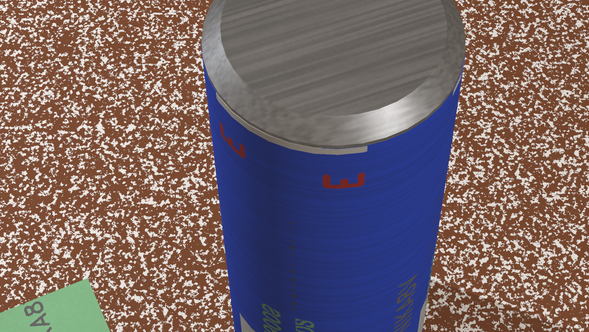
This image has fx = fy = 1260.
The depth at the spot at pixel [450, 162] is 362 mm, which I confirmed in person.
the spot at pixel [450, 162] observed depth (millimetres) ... 362
